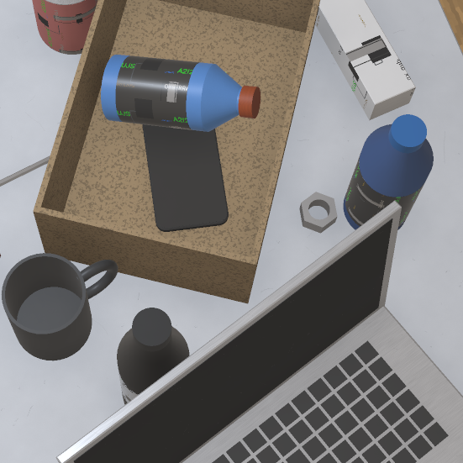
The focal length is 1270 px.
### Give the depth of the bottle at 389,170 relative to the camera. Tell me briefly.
I'd estimate 1.092 metres.

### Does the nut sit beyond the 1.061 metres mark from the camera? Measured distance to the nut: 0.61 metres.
No.

